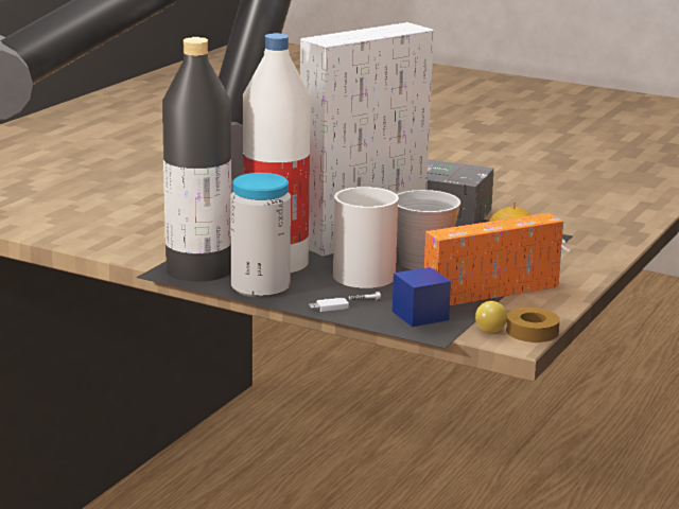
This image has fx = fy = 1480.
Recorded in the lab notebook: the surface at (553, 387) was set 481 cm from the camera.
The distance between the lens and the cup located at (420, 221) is 257 cm.
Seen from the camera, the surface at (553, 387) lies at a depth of 481 cm.
